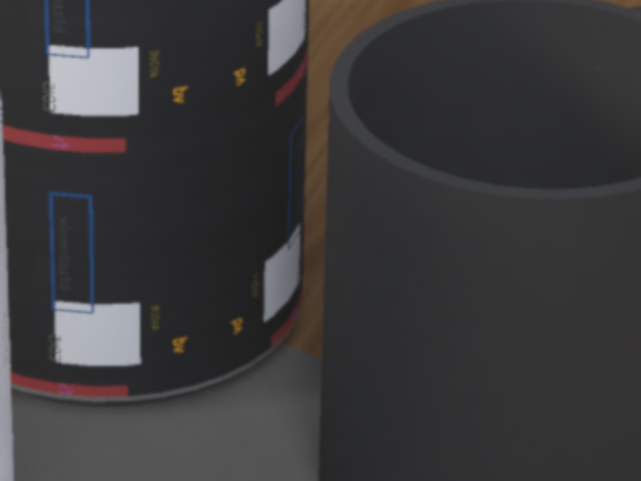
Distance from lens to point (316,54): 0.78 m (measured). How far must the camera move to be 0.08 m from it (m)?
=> Going by the figure you gave, it's 0.7 m.
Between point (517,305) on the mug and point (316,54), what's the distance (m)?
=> Straight line: 0.21 m.
